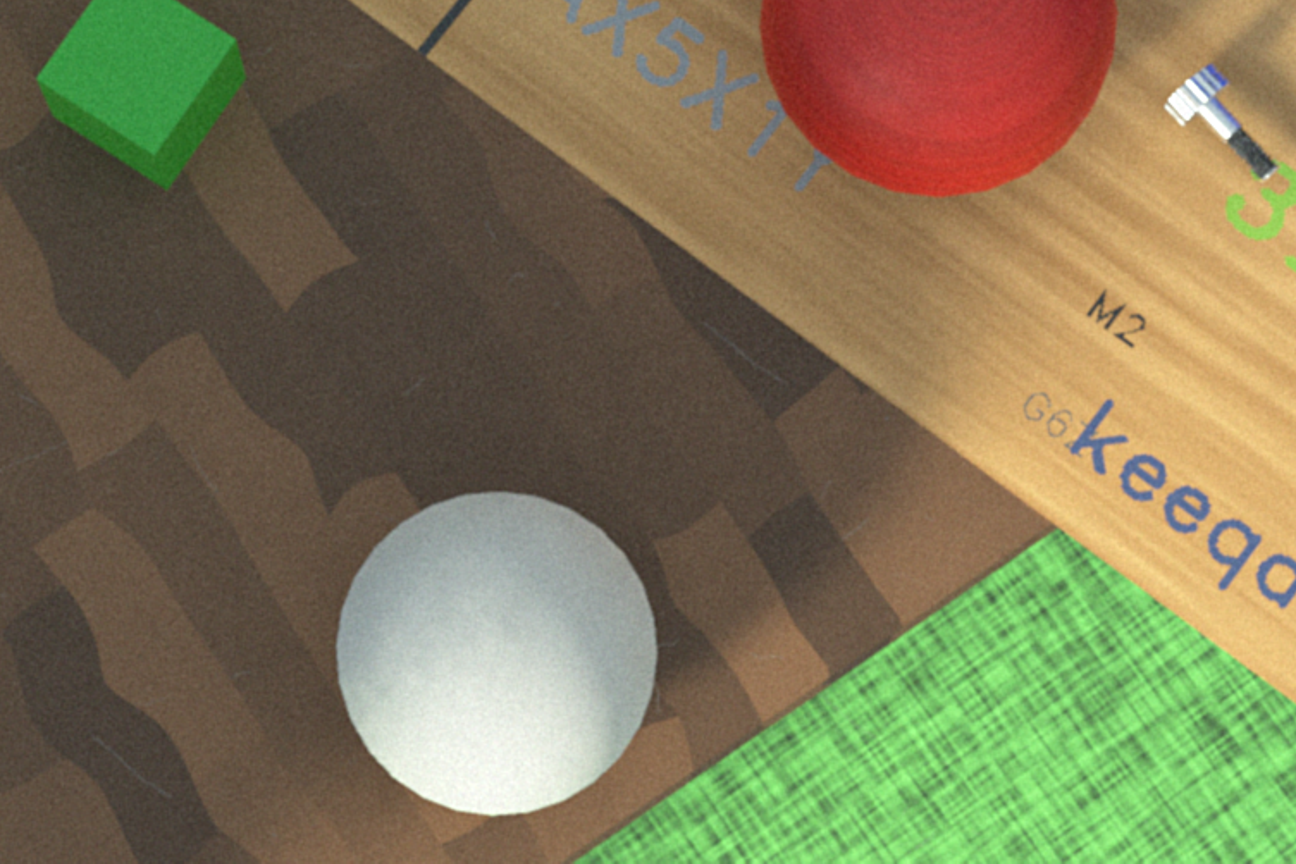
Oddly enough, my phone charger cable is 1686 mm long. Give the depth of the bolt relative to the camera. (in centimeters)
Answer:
Approximately 89.8cm.
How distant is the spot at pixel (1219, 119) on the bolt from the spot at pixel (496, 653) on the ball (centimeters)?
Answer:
21.1cm or so.
